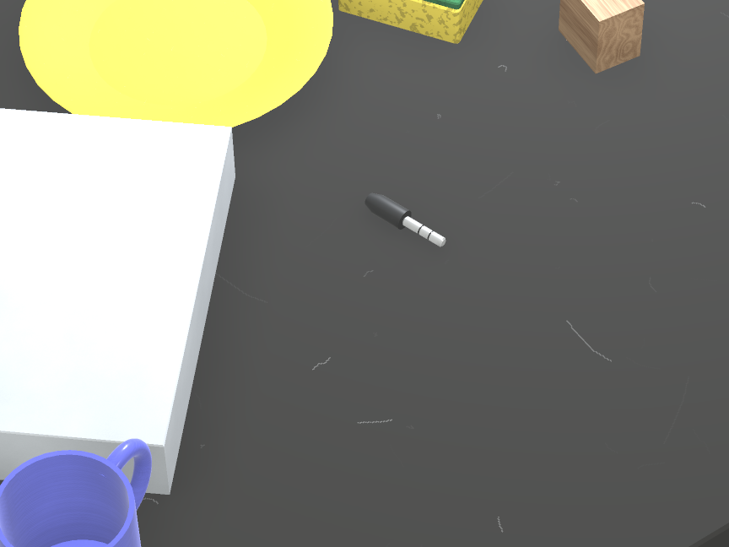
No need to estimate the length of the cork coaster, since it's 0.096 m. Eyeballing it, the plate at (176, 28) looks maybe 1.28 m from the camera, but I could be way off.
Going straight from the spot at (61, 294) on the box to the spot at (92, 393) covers 0.08 m.
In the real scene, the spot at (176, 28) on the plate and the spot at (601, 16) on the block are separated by 0.28 m, point to point.
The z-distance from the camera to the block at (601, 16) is 1.71 m.
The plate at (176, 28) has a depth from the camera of 1.77 m.
